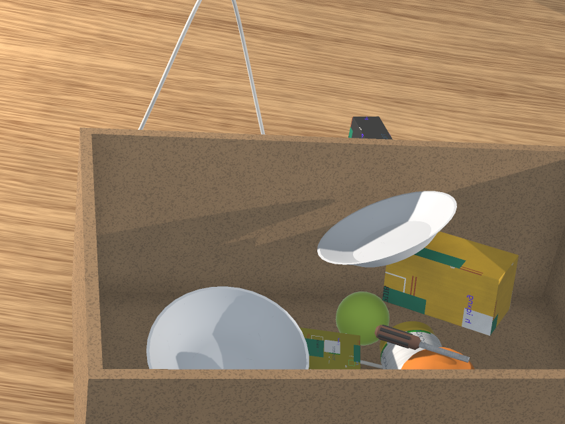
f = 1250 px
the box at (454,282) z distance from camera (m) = 1.3
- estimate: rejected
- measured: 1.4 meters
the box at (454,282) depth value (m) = 1.4
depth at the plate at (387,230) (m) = 1.5
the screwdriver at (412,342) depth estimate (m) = 1.3
